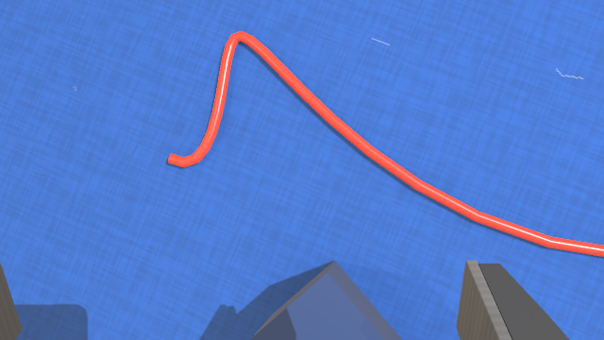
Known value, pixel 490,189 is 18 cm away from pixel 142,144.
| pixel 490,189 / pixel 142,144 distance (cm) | 18 |
